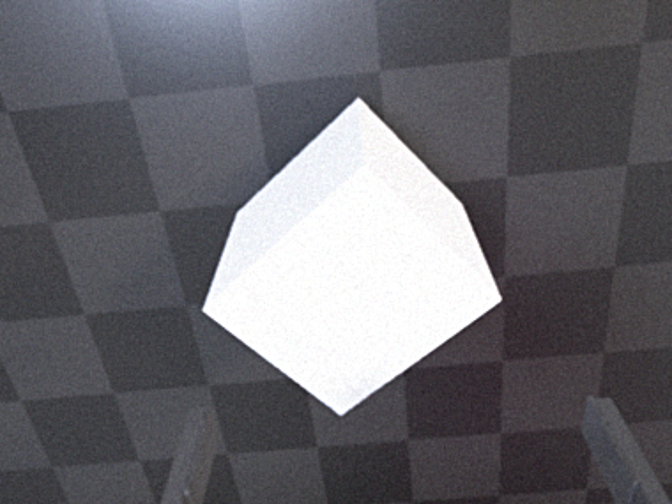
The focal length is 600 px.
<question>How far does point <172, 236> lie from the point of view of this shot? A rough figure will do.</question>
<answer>10 in</answer>
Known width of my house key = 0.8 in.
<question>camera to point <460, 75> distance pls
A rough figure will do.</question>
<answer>9 in</answer>
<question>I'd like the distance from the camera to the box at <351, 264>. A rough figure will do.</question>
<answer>7 in</answer>
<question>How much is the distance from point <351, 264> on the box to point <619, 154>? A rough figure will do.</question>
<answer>5 in</answer>
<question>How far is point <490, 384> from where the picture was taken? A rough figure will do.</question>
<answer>11 in</answer>
